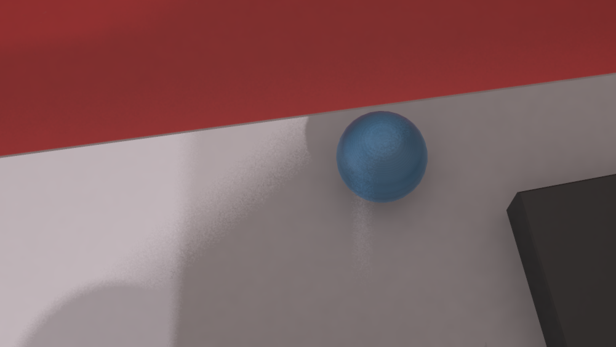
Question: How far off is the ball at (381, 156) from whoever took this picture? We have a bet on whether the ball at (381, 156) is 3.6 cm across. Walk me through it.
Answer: Physical span ≈ 3.8 cm
Opposite edges: (336, 156), (427, 156)
Span in pixels = 427 - 336 = 91 px
Focal length ≈ 680 px
Distance from the camera = focal length × physical span / span in pixels = 680 × 3.8 / 91 = 28.4 cm
